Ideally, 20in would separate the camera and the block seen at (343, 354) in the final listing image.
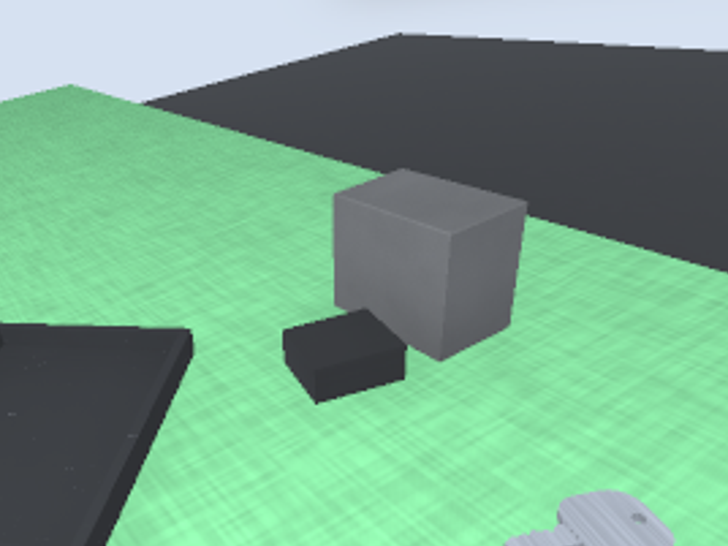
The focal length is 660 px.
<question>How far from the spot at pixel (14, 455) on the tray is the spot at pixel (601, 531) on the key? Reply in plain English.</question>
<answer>Approximately 8in.</answer>
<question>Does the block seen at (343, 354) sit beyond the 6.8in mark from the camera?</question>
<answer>yes</answer>
